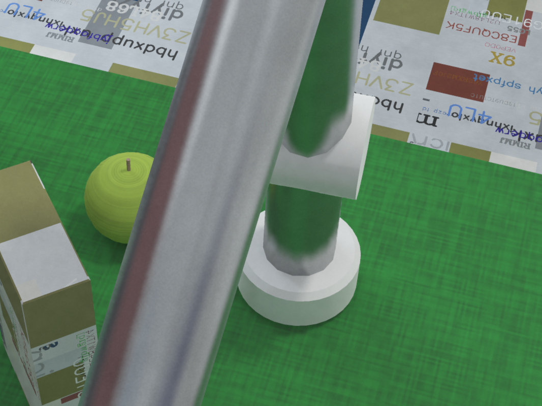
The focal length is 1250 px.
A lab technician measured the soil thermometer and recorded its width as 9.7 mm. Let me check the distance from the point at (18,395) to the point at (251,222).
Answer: Estimated: 337 mm.
